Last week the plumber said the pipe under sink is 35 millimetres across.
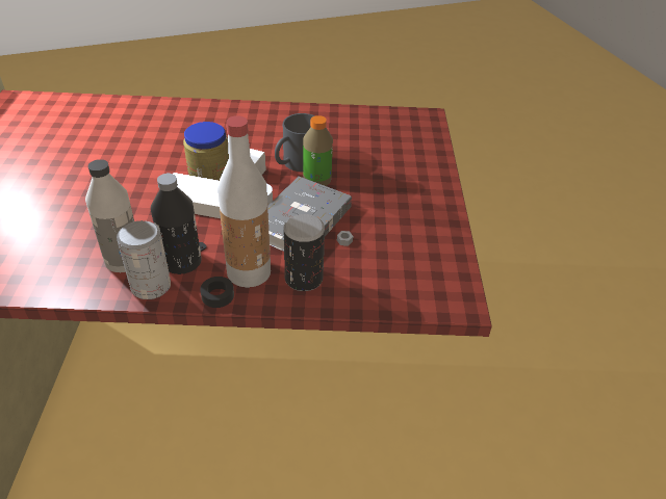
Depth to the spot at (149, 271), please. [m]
Somewhere near 0.975 m.

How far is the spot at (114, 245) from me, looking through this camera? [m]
Estimated at 1.021 m.

